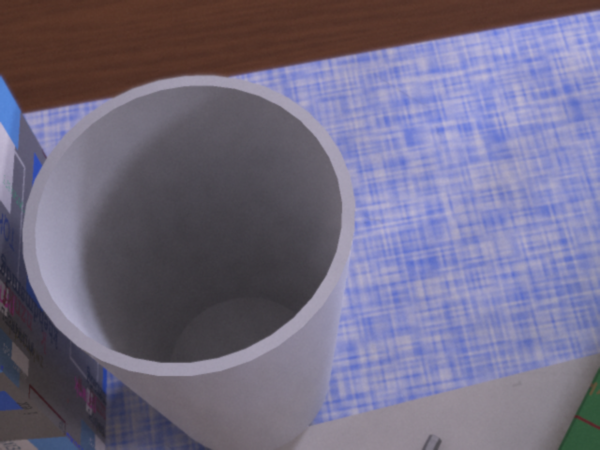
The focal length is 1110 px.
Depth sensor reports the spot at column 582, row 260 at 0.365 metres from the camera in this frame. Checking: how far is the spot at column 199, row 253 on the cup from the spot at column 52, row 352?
0.058 metres
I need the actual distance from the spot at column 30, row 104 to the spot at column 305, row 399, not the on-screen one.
1.065 metres
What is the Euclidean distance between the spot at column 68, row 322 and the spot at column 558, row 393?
0.167 metres
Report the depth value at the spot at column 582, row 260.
0.365 metres
